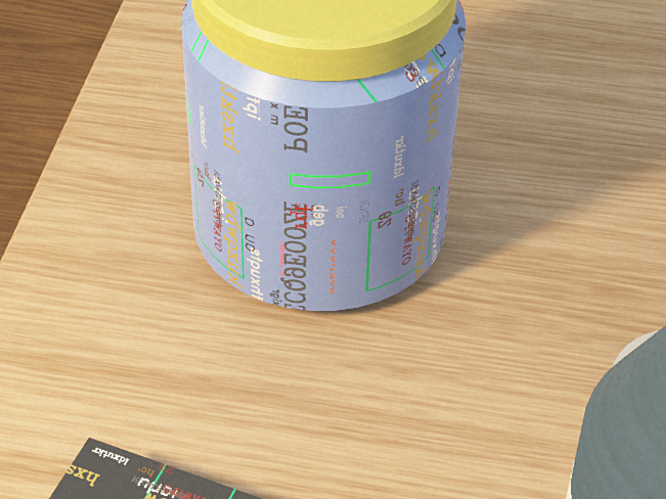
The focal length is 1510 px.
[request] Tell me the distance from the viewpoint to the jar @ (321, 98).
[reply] 42.8 centimetres
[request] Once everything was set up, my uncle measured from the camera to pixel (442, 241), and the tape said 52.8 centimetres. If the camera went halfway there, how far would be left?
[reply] 26.4 centimetres
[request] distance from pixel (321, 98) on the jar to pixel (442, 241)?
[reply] 10.3 centimetres
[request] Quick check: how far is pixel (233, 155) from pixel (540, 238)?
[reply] 12.9 centimetres
